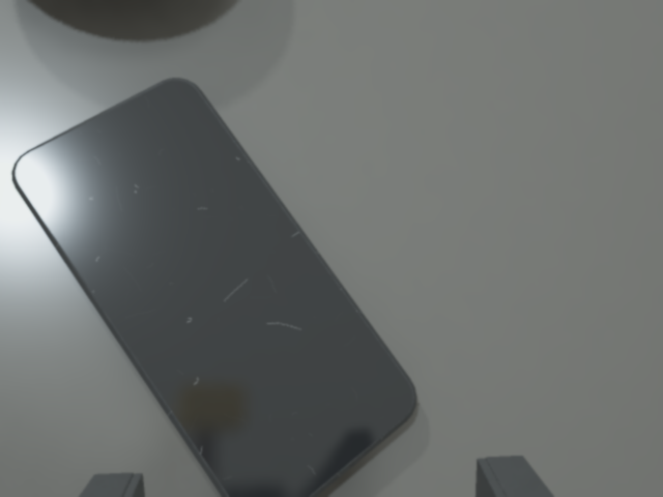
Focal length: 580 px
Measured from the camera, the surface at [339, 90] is 22.9cm away.
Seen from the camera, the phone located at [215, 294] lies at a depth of 19.2cm.
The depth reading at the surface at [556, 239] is 23.1cm.
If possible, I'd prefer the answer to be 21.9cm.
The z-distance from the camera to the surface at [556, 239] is 23.1cm.
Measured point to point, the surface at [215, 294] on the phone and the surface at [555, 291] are 12.9cm apart.
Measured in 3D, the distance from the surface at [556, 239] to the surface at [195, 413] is 15.1cm.
